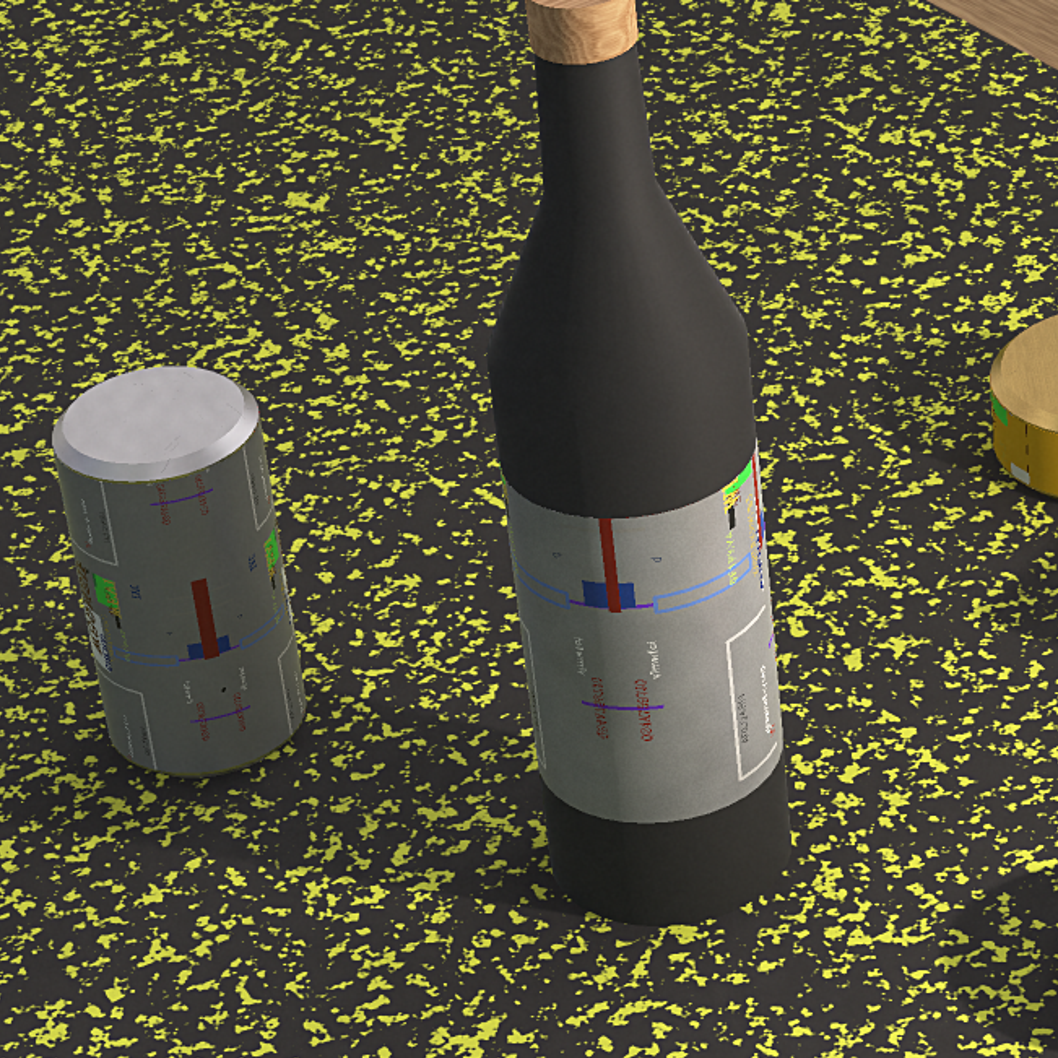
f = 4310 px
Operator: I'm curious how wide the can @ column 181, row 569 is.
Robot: 0.07 meters.
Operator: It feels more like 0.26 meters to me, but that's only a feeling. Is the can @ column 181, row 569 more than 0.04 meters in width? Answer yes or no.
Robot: Yes.
